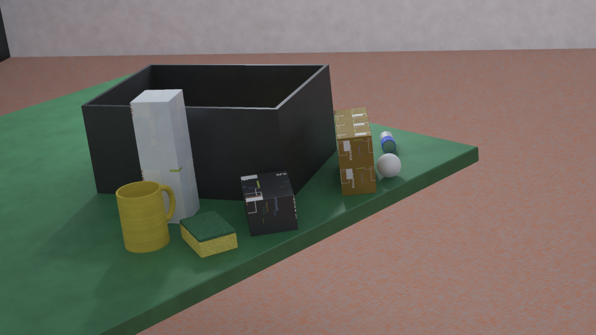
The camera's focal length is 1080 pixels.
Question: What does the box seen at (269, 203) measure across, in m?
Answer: 0.08 meters

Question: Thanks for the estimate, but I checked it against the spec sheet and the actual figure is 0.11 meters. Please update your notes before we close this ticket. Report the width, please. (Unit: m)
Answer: 0.11 meters

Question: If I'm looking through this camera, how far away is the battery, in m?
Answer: 2.79 meters

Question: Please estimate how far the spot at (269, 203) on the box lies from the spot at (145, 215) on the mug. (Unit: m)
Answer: 0.27 meters

